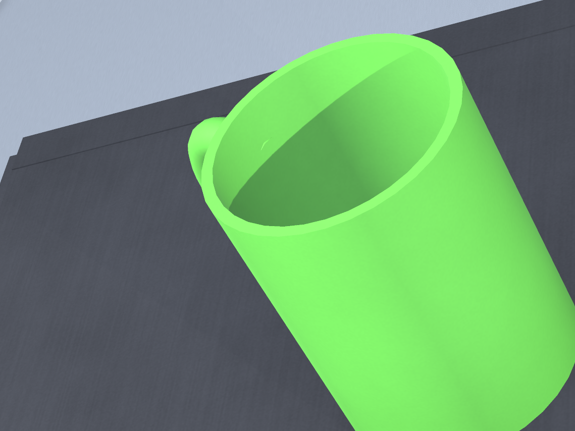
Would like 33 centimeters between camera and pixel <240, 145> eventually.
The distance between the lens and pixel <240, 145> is 43 centimeters.
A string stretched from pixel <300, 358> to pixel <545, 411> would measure 8 centimeters.
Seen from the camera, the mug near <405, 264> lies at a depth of 39 centimeters.
